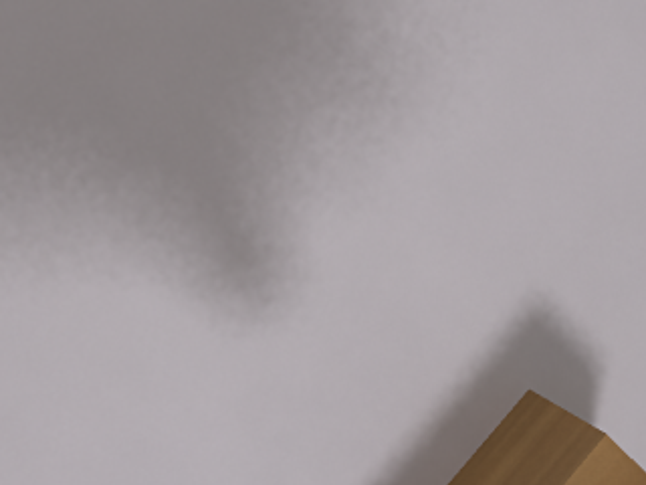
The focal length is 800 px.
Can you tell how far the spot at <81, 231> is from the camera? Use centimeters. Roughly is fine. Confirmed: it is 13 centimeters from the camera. According to the information above, 13 centimeters.
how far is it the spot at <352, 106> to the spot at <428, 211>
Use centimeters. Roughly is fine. Straight line: 2 centimeters.
